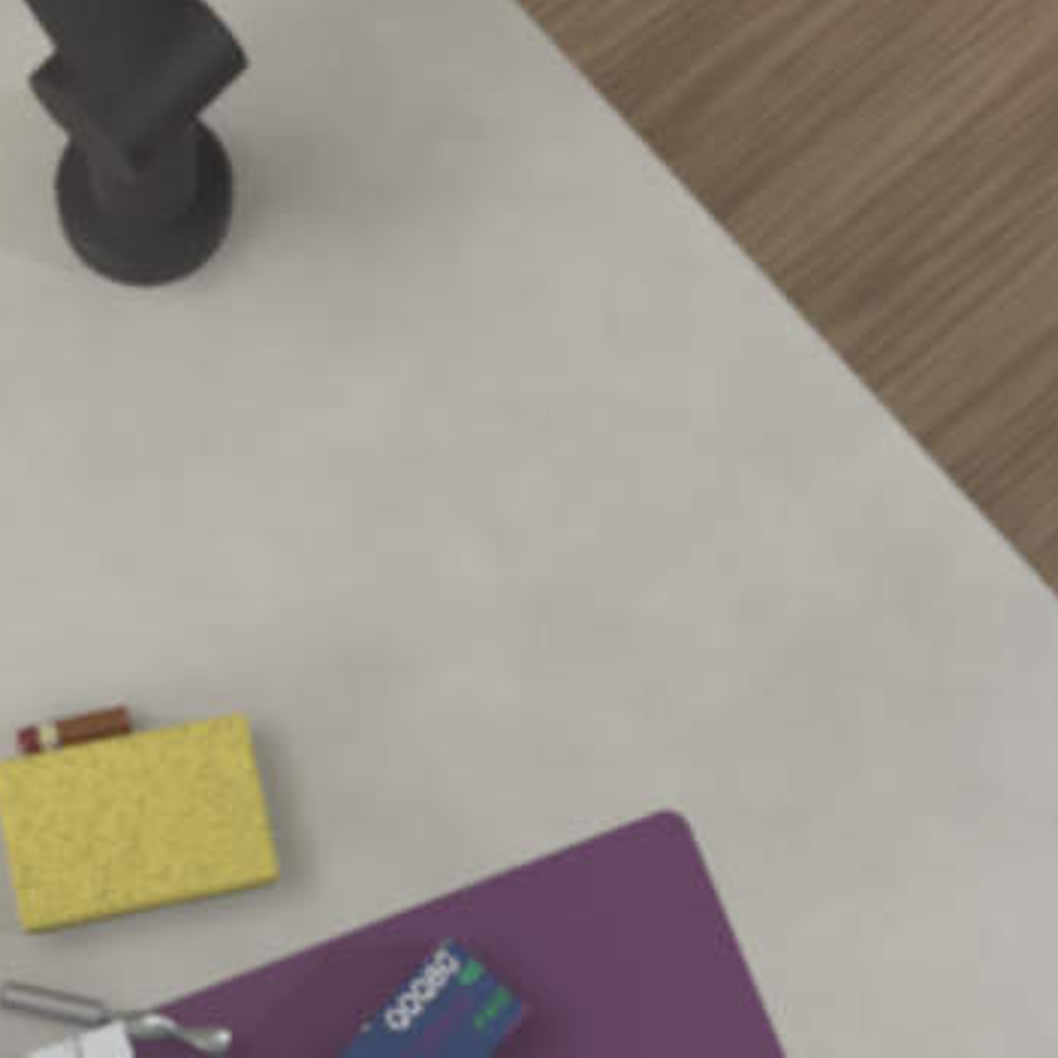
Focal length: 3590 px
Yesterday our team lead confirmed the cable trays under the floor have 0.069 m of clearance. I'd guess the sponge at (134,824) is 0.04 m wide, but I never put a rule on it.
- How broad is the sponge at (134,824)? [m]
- Probably around 0.07 m.
